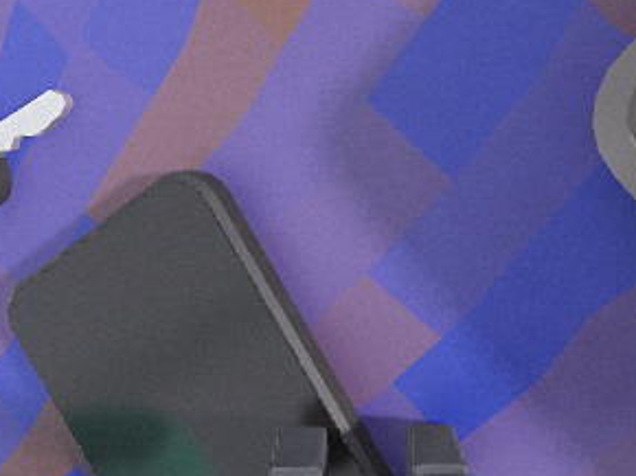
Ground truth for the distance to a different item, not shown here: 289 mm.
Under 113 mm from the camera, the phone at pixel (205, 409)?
No
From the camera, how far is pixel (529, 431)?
It's about 122 mm away.
